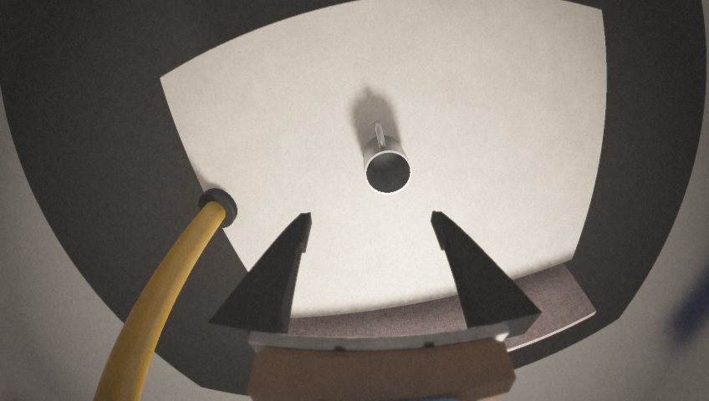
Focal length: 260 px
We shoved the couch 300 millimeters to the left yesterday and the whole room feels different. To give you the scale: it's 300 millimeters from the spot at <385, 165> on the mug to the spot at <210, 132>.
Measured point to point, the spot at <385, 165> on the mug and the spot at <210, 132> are 300 millimeters apart.
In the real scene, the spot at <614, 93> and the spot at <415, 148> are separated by 1792 millimeters, point to point.
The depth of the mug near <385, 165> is 407 millimeters.
